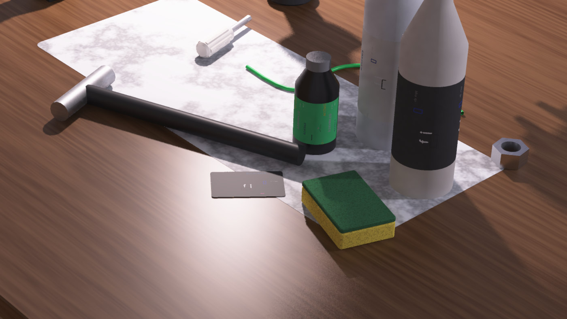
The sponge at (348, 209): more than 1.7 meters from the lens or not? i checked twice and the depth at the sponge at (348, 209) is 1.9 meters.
yep

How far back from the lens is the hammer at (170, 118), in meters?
2.1

